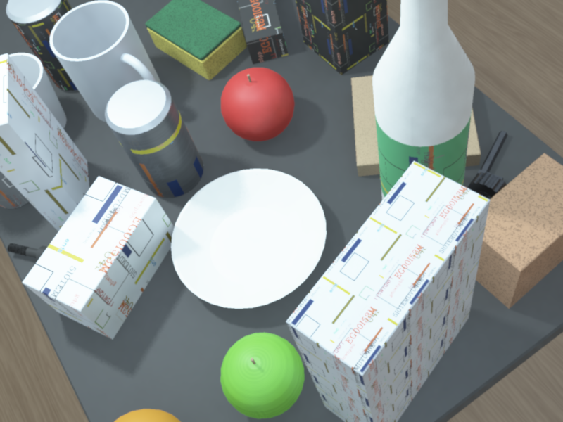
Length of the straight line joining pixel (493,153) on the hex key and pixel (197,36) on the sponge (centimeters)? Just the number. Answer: 36.4
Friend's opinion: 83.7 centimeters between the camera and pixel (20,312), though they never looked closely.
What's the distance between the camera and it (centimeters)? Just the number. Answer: 164.9
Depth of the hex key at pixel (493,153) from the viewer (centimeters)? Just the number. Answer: 66.3
